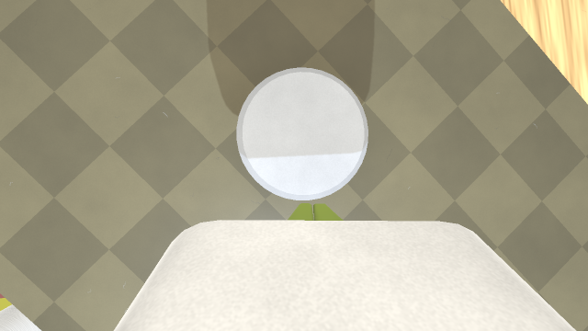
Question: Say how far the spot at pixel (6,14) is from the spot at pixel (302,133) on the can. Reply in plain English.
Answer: 22.1 centimeters

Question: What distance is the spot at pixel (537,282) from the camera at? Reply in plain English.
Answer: It's roughly 22.6 centimeters from the lens.

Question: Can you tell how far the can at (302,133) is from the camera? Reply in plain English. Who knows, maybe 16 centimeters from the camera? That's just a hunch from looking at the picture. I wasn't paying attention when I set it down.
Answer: The depth is 17.3 centimeters.

